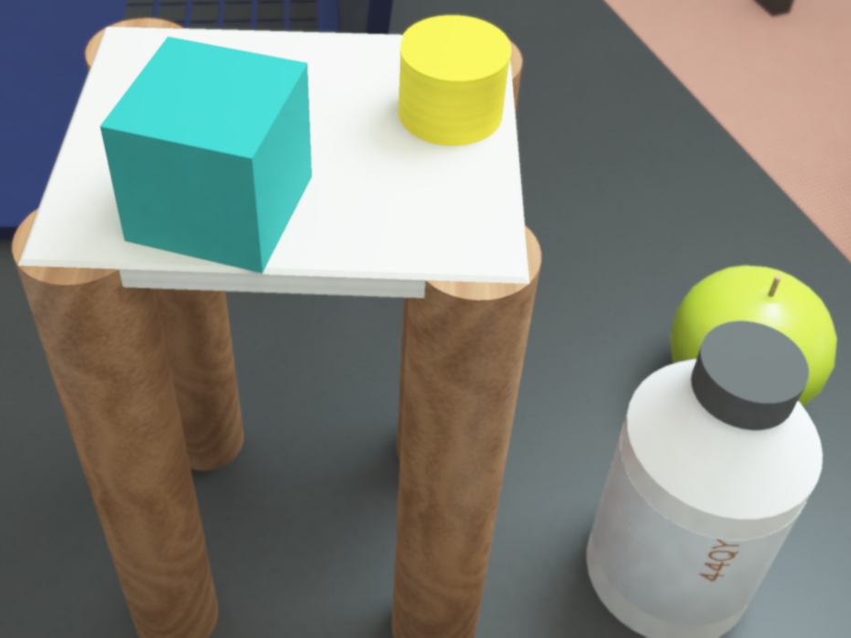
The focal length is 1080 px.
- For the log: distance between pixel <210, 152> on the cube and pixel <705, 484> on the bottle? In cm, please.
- About 18.6 cm
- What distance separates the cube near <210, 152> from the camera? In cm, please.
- About 21.6 cm
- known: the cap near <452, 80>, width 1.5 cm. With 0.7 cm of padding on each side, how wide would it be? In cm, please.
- 2.9 cm
